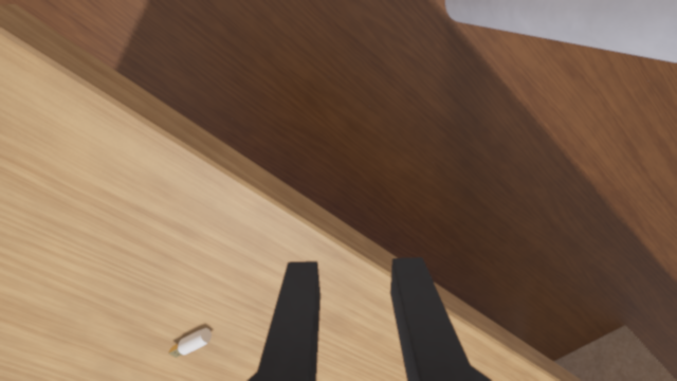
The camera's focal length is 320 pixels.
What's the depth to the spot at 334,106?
78.7 centimetres
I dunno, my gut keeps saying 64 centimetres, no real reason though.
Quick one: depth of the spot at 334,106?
78.7 centimetres
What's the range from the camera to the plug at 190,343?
25.1 centimetres
